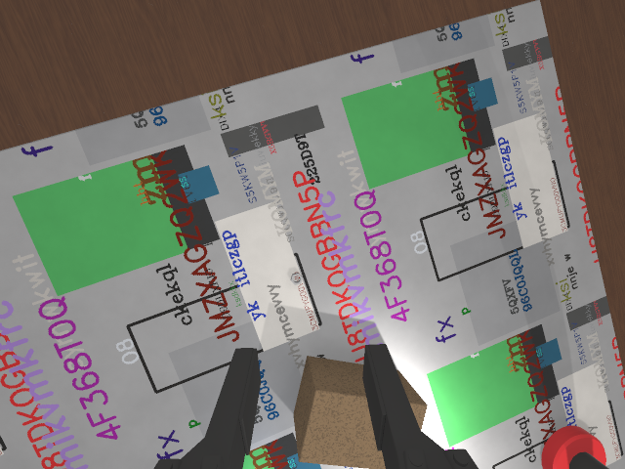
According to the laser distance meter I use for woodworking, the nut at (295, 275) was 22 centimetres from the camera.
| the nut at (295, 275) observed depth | 22 centimetres |
